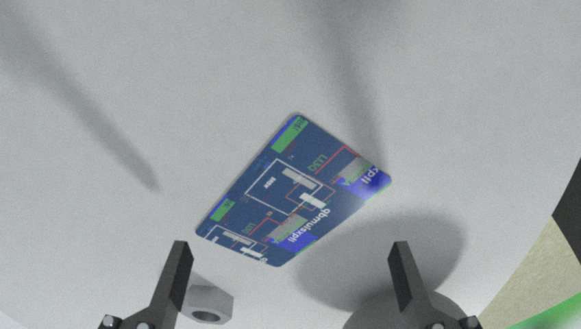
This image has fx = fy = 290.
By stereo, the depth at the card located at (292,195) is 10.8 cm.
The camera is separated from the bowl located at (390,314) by 13.5 cm.
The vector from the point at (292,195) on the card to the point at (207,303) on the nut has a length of 9.2 cm.
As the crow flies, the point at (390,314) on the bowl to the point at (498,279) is 11.9 cm.
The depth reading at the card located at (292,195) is 10.8 cm.
